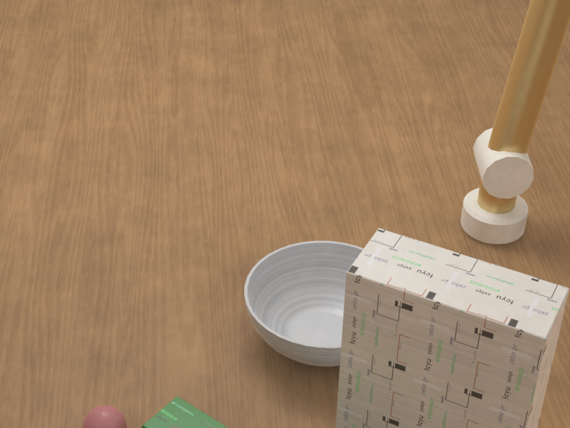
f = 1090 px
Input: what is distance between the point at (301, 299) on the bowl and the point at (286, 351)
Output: 4.6 inches
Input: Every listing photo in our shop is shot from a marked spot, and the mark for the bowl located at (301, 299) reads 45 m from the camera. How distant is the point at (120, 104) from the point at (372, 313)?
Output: 28.1 inches
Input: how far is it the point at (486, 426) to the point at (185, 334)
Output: 14.3 inches
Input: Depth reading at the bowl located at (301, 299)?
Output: It looks closer to 45.3 inches, so I'd double-check that 45 m.
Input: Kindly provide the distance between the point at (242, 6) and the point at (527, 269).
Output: 28.5 inches
